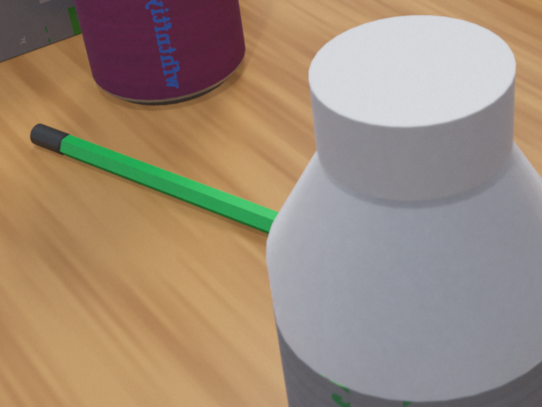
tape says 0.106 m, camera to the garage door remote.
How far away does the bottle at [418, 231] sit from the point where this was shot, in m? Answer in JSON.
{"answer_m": 0.161}
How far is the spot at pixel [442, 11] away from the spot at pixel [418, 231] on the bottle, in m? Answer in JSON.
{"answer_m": 0.243}
